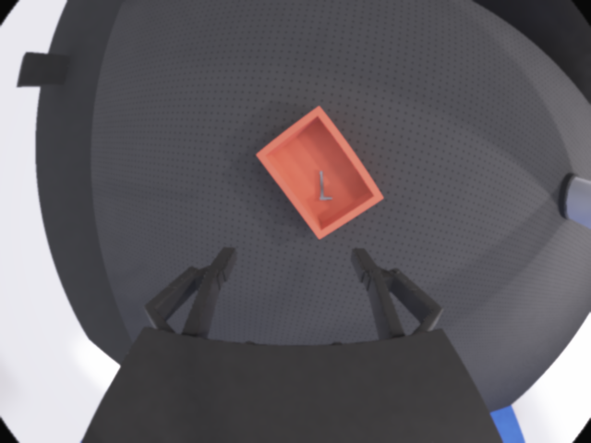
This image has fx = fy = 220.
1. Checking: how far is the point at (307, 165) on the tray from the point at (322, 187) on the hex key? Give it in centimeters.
About 3.2 cm.
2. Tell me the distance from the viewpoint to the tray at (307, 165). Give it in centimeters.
About 25.5 cm.
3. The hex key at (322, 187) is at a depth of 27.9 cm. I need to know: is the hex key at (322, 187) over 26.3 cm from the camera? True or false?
True.
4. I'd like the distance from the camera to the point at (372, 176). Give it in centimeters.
About 27.1 cm.
